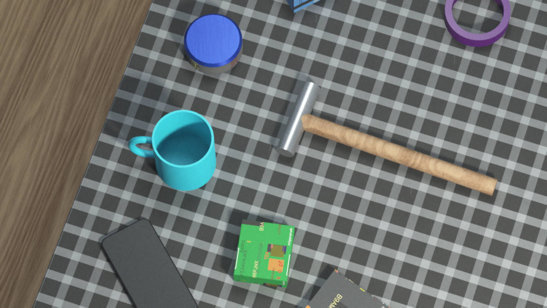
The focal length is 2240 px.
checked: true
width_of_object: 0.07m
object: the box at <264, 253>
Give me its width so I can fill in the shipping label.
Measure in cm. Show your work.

True span ≈ 7.0 cm (from the question)
There's nothing to calculate: the width is 7.0 cm.
